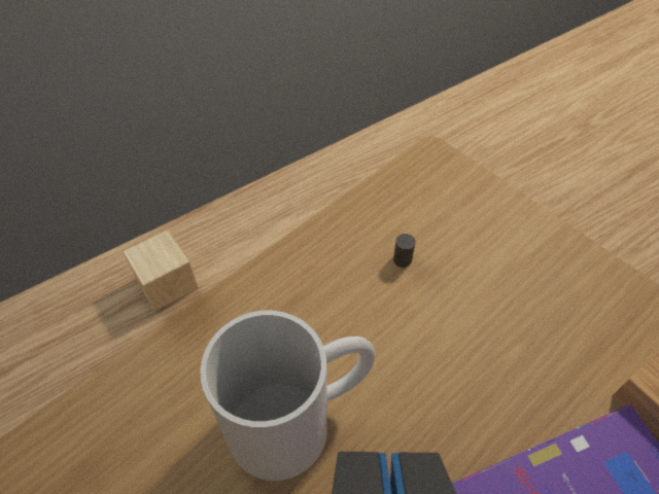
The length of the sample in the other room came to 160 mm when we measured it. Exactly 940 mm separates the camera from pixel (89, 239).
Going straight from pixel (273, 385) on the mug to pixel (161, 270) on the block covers 128 mm.
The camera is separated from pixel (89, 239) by 940 mm.
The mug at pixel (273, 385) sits 448 mm from the camera.
